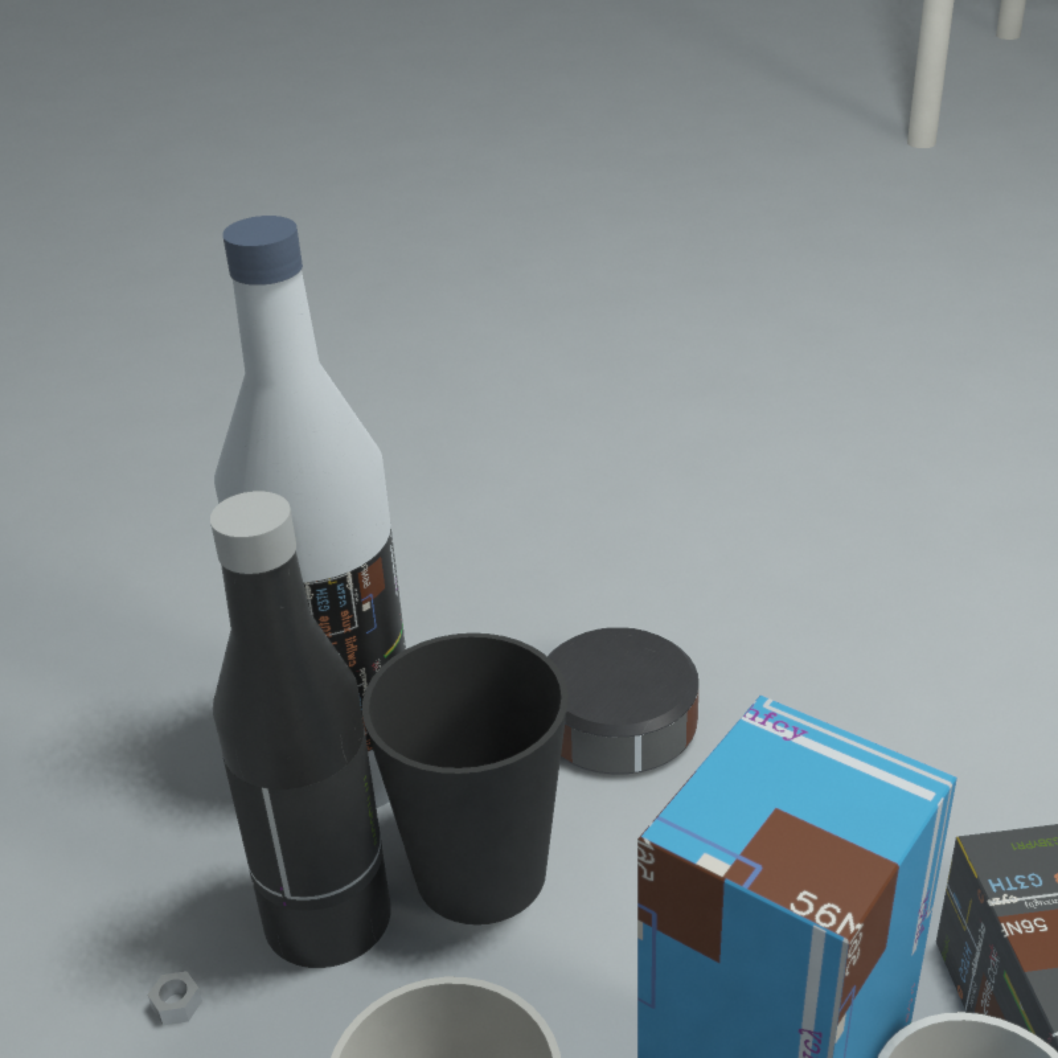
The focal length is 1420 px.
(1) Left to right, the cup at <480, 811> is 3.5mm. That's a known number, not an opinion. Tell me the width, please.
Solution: 3.5mm can't be right. It looks like about 78mm.
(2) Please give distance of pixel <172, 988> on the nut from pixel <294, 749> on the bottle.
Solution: It's about 151mm.
